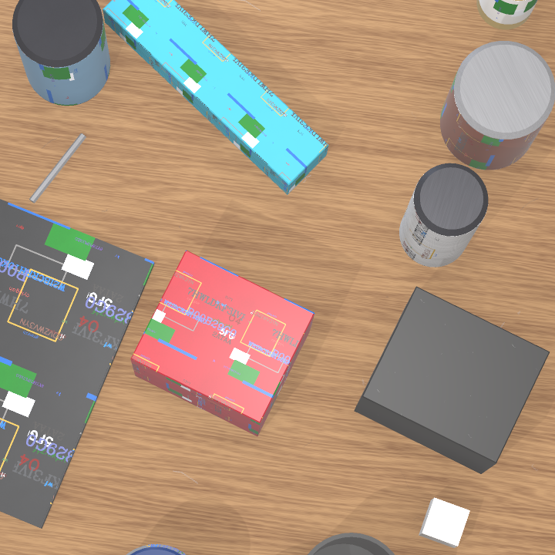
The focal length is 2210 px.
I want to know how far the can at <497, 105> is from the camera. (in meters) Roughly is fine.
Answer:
1.6 metres
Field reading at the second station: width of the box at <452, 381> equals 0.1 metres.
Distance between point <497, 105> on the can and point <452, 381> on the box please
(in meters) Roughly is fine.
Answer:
0.2 metres
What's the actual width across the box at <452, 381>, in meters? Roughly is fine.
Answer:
0.1 metres
